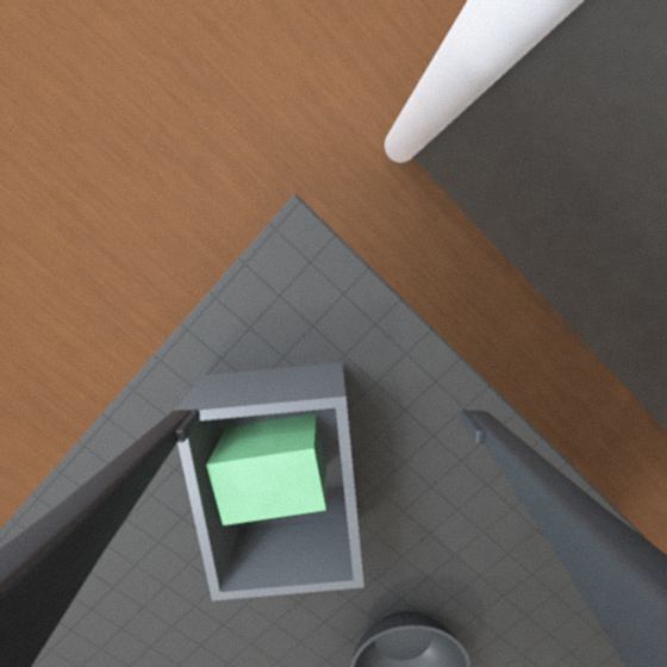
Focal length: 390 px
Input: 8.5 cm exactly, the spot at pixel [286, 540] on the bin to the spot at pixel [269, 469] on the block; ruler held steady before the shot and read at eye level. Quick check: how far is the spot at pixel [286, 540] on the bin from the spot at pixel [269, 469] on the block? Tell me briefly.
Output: 8.5 cm
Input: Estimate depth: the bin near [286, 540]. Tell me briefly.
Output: 29 cm from the camera.
